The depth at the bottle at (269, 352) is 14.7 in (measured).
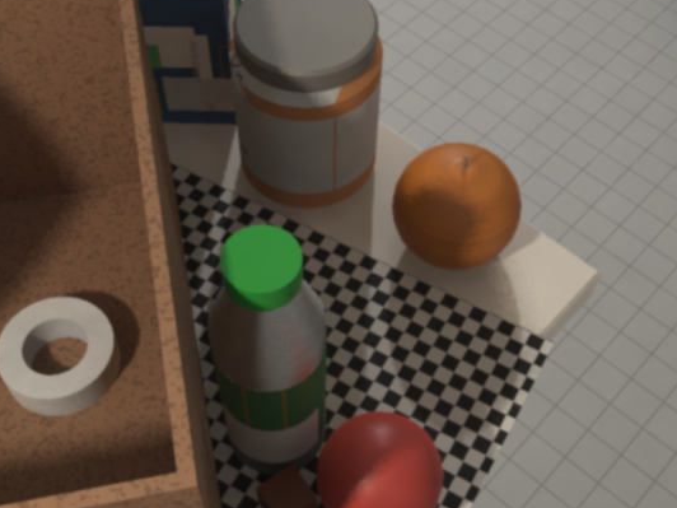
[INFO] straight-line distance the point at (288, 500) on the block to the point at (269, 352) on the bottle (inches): 3.9
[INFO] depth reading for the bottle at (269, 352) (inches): 14.7
